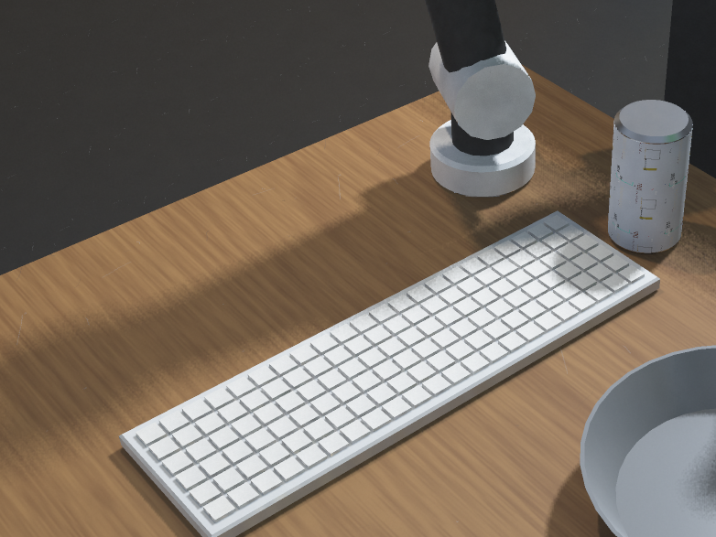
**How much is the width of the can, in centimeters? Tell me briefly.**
About 6.4 cm.

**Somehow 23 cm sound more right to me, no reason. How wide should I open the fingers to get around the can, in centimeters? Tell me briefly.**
6.4 cm or so.

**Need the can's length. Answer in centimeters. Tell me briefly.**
About 13.3 cm, I think.

